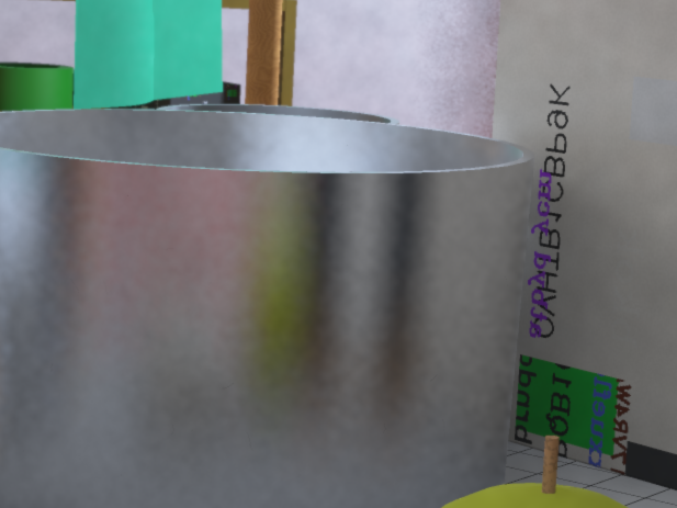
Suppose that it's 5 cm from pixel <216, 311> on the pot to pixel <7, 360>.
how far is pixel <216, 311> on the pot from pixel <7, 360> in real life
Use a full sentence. Taking depth into account, pixel <216, 311> on the pot and pixel <7, 360> are 5 cm apart.
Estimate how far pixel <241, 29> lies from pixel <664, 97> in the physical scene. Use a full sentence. Going straight from pixel <664, 97> to pixel <241, 29> covers 232.6 cm.
